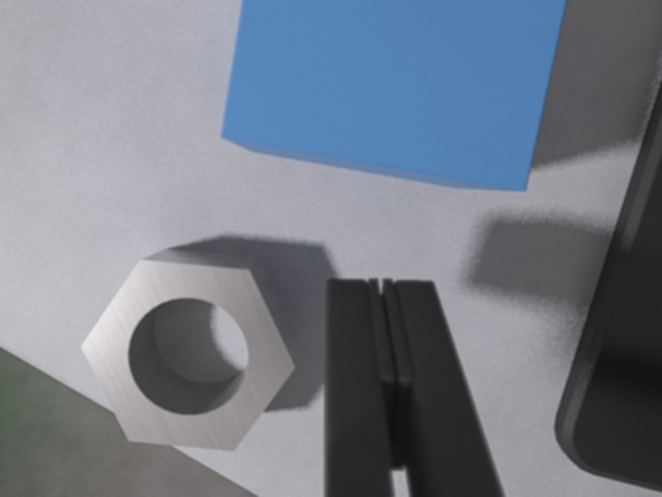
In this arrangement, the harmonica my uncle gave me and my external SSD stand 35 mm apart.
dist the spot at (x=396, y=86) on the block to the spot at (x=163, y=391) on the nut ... 83 mm
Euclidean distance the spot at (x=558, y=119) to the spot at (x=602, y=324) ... 47 mm
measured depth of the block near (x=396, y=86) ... 92 mm
